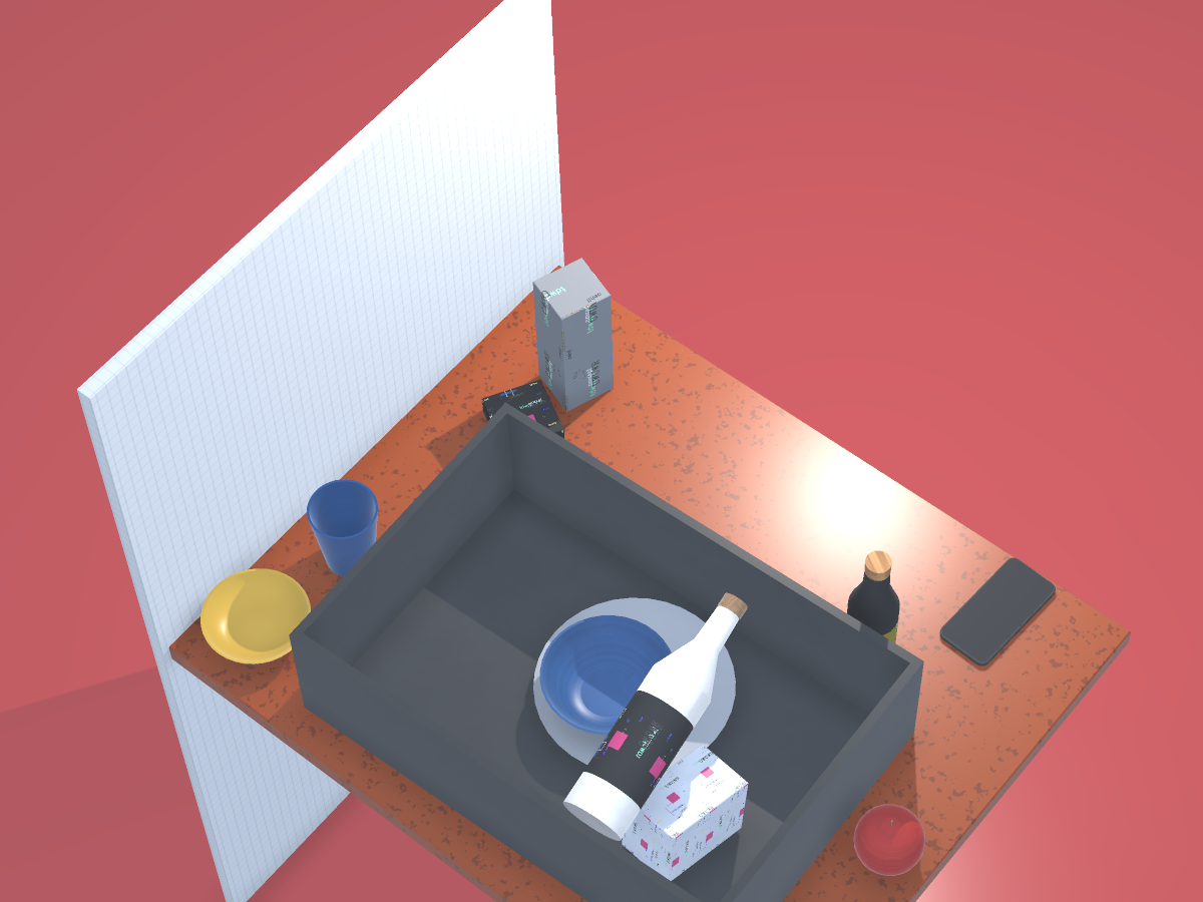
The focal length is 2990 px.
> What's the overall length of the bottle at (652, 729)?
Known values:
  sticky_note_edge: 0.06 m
around 0.31 m
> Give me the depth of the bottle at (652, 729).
around 3.29 m
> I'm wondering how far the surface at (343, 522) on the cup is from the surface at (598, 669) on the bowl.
around 0.37 m
